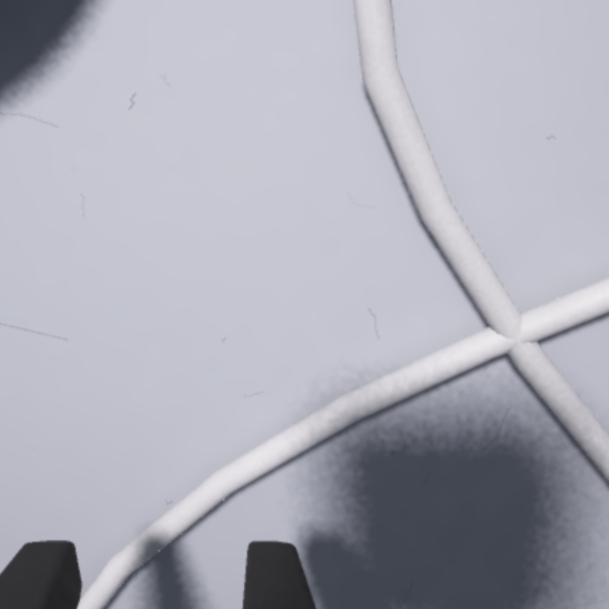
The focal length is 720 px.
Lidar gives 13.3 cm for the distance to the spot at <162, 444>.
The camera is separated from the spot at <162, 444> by 13.3 cm.
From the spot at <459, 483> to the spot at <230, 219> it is 6.5 cm.
